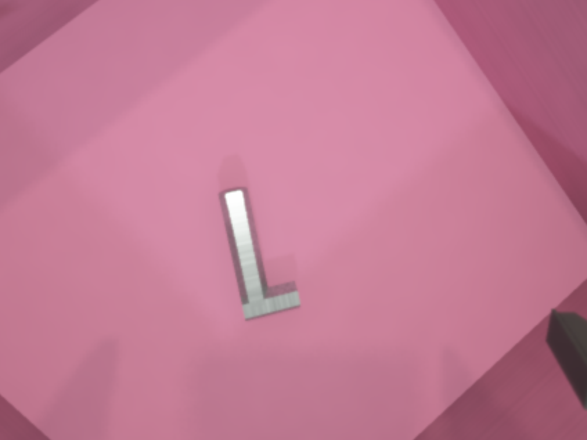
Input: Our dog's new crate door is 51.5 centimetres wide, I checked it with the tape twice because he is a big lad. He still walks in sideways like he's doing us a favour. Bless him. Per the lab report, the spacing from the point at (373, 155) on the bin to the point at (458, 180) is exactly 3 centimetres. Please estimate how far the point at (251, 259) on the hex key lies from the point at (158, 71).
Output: 5.9 centimetres
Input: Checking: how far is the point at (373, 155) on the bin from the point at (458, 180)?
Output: 3 centimetres
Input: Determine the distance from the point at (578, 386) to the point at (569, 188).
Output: 11.9 centimetres
